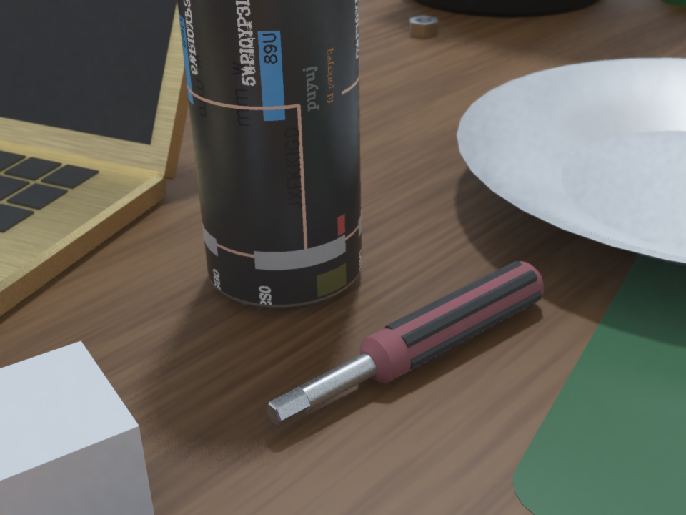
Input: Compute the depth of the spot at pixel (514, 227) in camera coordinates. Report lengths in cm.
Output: 34.9cm.
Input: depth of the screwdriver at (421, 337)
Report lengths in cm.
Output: 26.8cm.
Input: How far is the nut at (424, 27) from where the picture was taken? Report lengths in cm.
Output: 54.7cm.
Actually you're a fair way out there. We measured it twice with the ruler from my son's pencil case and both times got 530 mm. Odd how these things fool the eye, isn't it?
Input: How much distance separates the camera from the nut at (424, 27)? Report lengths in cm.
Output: 53cm.
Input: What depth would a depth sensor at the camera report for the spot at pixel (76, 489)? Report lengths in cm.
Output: 19.1cm.
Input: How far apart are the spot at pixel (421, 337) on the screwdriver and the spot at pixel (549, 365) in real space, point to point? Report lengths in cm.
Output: 4cm.
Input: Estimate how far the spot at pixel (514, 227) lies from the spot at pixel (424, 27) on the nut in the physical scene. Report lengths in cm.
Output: 22.6cm.
